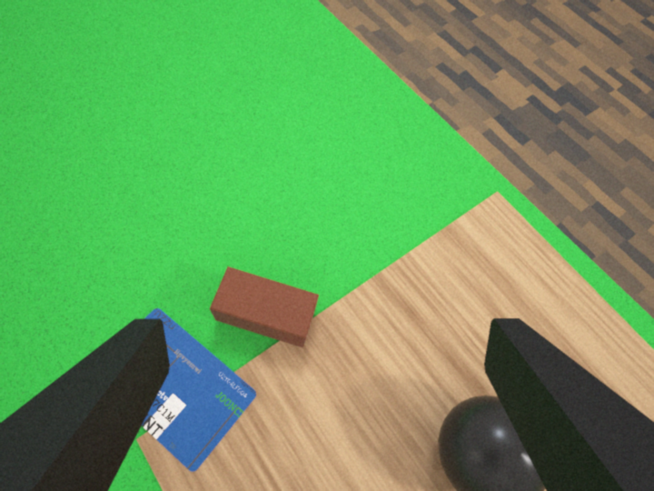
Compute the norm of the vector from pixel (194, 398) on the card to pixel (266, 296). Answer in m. 0.073 meters
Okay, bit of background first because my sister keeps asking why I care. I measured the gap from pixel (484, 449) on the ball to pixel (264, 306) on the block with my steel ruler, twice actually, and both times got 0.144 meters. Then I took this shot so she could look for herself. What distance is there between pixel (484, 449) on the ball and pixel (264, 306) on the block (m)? 0.144 meters
